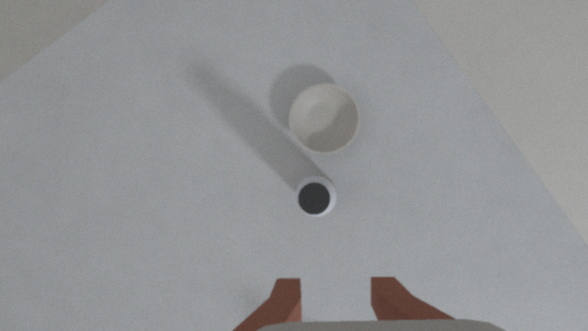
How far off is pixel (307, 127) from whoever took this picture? 45.3 centimetres
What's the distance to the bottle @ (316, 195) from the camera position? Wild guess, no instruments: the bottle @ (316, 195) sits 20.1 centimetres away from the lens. 33.8 centimetres
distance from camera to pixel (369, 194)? 44.8 centimetres
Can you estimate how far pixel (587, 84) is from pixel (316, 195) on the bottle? 125.6 centimetres
